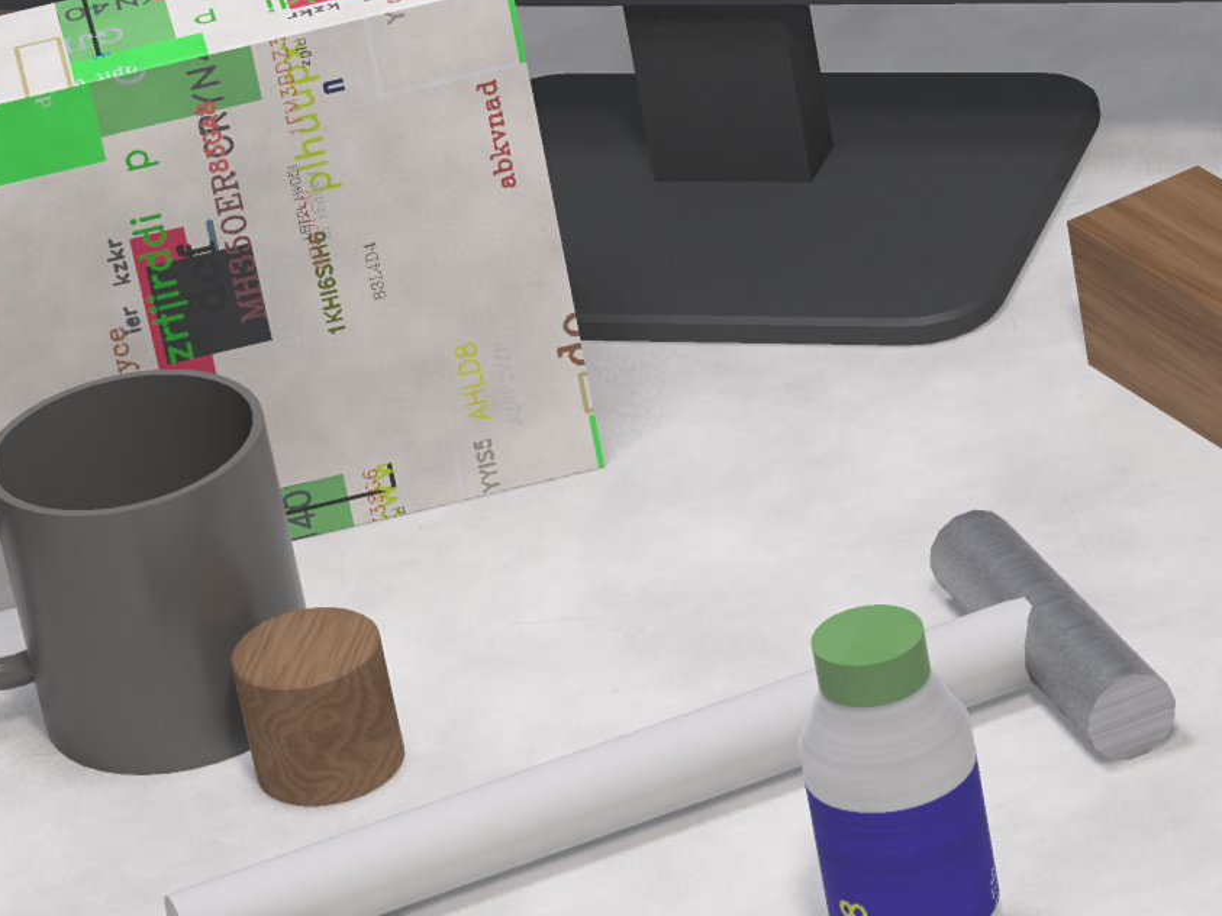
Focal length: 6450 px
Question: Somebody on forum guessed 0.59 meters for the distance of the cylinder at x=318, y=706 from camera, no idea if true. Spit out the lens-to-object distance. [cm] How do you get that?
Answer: Real size: about 4.3 cm
Edge pixels: (245, 723), (391, 690)
Size in the image = sqrt((391 - 245)^2 + (723 - 690)^2) = 150 px
Distance = focal length * real size / size in the image = 6450 * 4.3 / 150 = 184.9 cm
